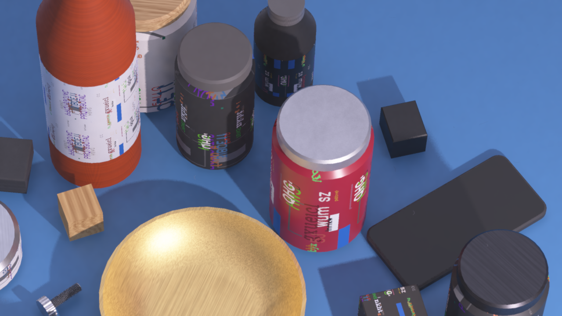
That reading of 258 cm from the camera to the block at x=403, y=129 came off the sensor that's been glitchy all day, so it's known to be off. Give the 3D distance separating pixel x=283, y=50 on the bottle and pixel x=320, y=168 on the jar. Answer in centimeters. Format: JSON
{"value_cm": 15}

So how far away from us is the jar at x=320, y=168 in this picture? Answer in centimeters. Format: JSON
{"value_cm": 179}

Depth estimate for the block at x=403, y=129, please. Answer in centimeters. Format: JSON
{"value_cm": 194}

